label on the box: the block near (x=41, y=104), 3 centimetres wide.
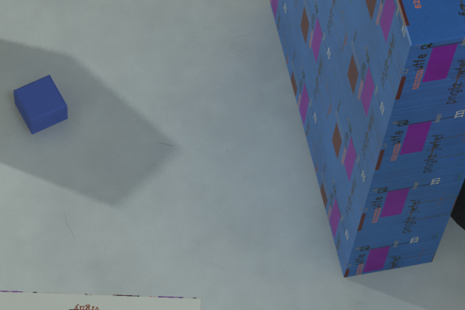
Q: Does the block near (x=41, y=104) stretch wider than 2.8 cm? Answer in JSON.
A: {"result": true}
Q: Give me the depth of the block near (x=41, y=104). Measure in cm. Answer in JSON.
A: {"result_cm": 123.7}
